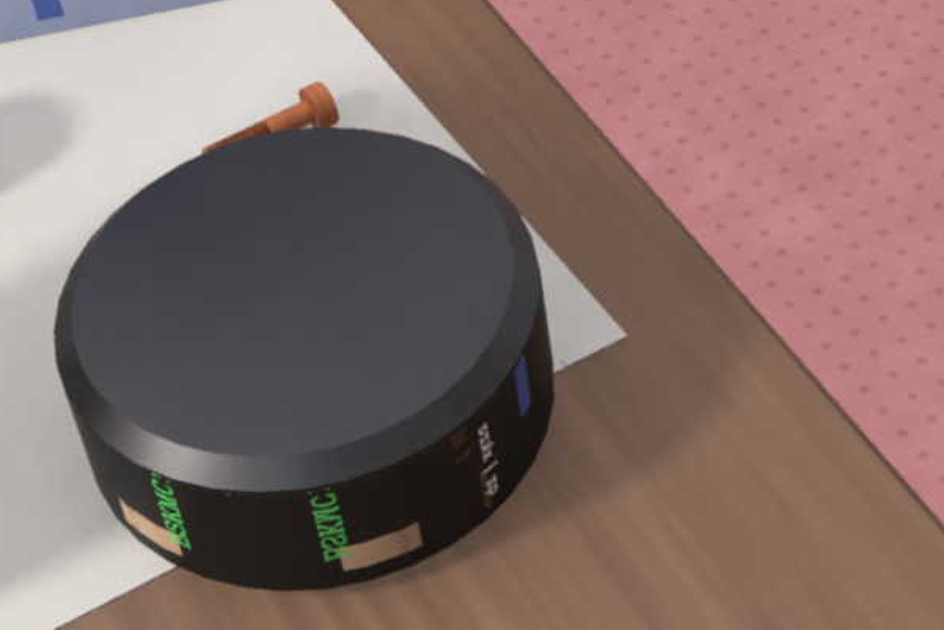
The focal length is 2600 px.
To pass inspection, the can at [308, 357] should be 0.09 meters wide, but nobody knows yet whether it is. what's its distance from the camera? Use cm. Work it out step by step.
True span ≈ 8.2 cm
Edges: (81, 434), (541, 281)
Span in pixels = √((541 − 81)² + (434 − 281)²) = 485 px
Distance from the camera = focal length × true span ÷ span in pixels = 2600 × 8.2 ÷ 485 = 44.0 cm
